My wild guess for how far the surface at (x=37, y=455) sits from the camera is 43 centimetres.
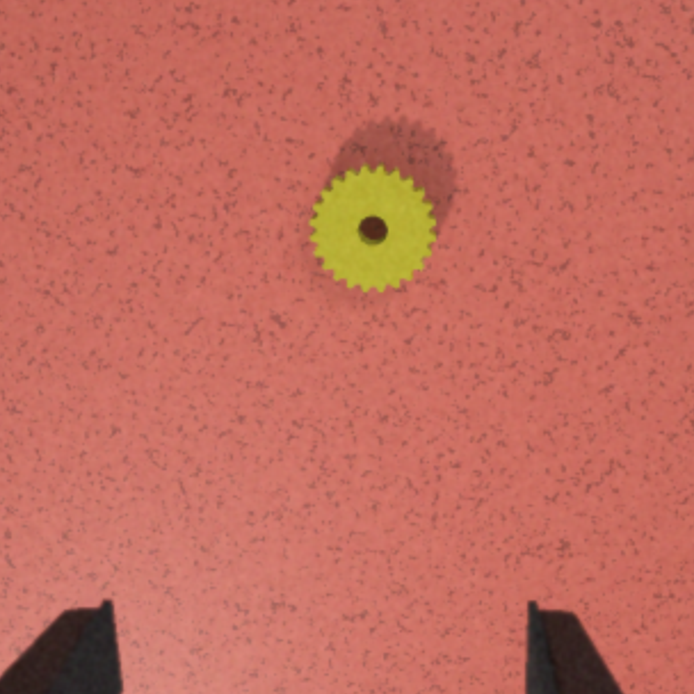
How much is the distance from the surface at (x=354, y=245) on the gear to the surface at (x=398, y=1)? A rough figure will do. approximately 8 centimetres
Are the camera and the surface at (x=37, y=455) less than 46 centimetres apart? yep
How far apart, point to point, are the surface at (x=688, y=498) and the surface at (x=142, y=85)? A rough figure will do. approximately 24 centimetres
